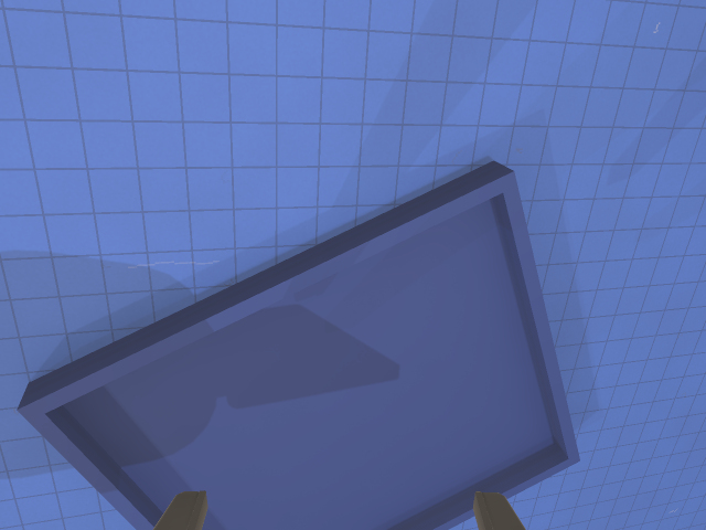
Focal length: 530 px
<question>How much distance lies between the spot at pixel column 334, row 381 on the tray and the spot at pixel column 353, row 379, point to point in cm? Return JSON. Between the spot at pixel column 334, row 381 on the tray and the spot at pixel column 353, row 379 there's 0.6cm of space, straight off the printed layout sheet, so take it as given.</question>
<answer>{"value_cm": 0.6}</answer>
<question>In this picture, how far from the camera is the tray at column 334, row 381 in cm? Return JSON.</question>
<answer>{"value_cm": 16.4}</answer>
